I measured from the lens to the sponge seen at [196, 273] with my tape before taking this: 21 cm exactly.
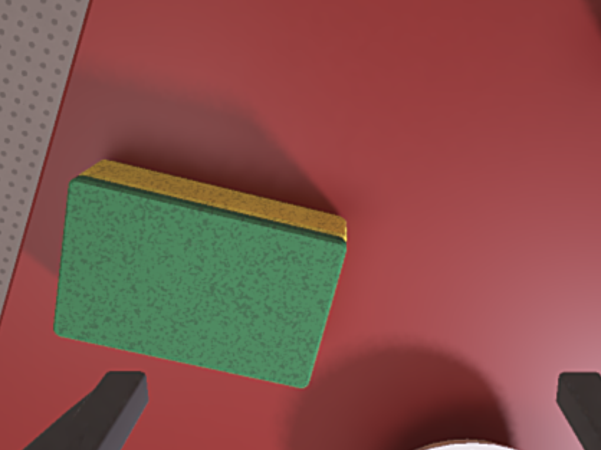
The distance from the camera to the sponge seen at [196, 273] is 21 cm.
